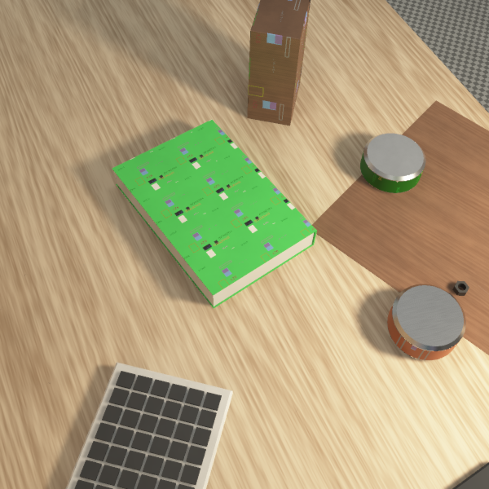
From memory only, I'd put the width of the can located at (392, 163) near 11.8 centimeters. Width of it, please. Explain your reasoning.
Depth ≈ 81.8 cm
Edges: (363, 151), (420, 174)
Apparent span = √((420 − 363)² + (174 − 151)²) = 61 px
Focal length ≈ 610 px
True span = depth × apparent span ÷ focal length = 81.8 × 61 ÷ 610 = 8.2 cm
